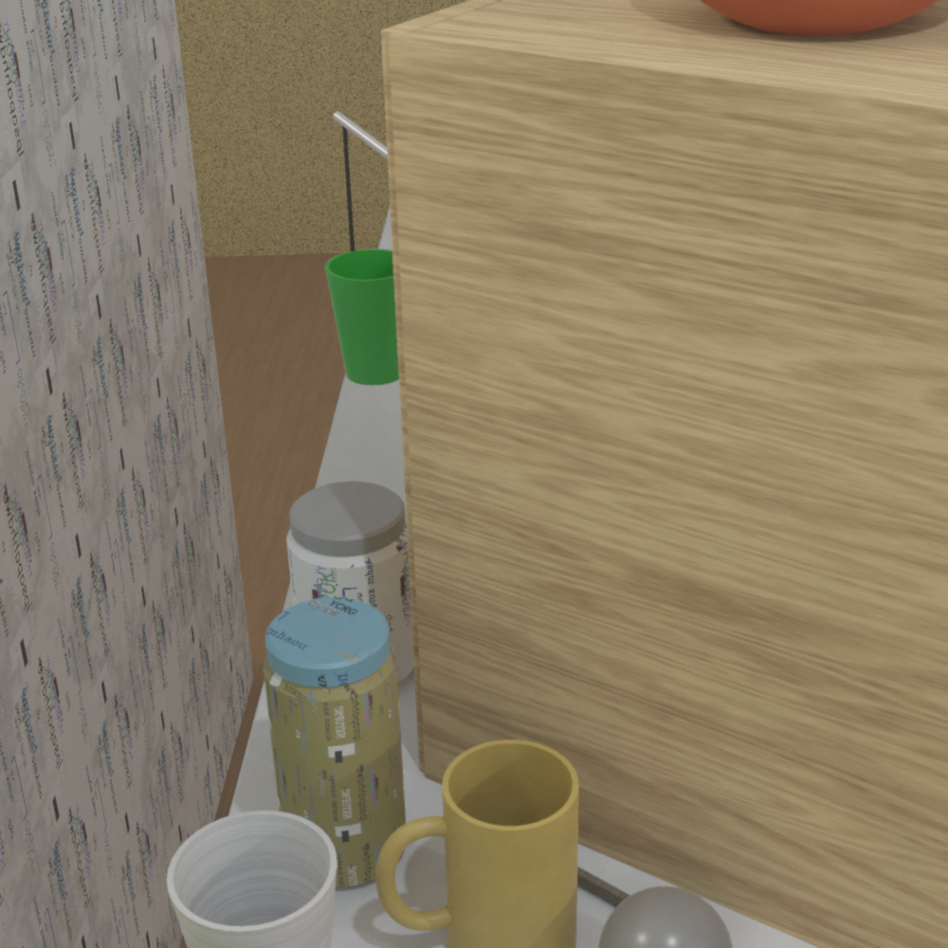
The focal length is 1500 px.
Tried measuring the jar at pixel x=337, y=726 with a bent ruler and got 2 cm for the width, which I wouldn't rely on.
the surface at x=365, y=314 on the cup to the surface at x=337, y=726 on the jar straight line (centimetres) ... 46.3
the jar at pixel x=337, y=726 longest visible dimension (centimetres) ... 16.1
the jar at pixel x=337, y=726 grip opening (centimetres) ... 6.8
